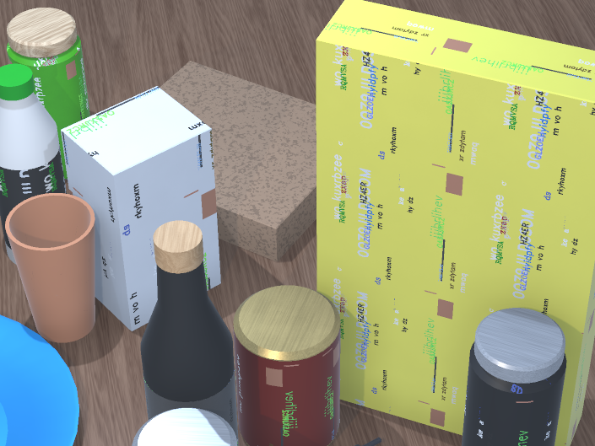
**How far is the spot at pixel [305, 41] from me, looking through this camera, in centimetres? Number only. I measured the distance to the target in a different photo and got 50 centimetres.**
152.2

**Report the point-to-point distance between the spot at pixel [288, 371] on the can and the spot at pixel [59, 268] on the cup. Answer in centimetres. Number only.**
20.6

